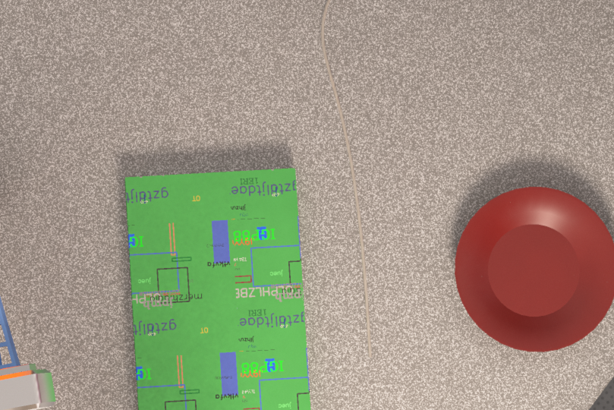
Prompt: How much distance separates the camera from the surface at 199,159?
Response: 2.63 meters

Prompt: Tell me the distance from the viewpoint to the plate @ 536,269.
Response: 2.64 meters

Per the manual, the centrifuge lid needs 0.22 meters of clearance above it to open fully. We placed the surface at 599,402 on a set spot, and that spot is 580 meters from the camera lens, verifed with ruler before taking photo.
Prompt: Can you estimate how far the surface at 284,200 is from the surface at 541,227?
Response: 0.25 meters

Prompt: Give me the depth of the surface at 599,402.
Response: 580 meters can't be right. It looks like about 3.3 meters.

